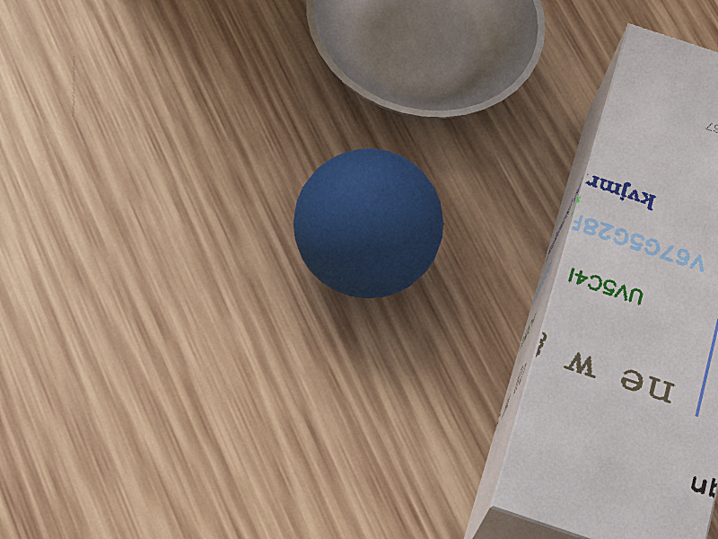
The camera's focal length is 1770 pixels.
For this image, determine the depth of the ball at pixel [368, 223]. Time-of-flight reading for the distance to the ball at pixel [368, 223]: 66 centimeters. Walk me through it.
Depth = 66.0 cm (from the question)
Answer: 66.0 cm
